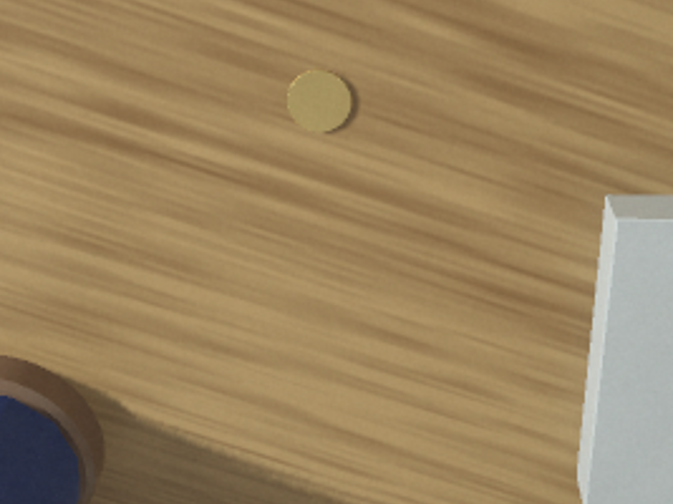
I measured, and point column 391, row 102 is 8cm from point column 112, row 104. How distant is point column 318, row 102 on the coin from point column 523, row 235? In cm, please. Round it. 7
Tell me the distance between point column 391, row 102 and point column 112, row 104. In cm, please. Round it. 8
